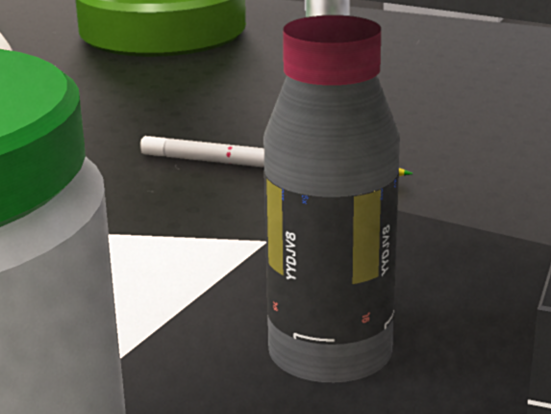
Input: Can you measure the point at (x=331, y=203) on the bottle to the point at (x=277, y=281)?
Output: about 3.8 centimeters
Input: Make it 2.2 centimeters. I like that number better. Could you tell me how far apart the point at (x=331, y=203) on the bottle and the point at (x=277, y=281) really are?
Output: about 3.8 centimeters
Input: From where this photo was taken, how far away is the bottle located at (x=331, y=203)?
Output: about 33 centimeters
